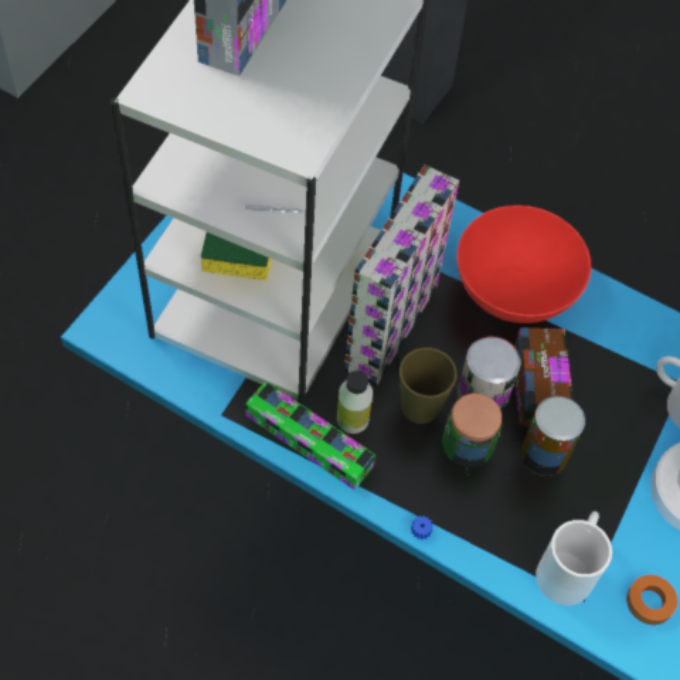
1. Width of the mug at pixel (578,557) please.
0.08 meters
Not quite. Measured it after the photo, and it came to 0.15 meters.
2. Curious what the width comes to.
0.15 meters
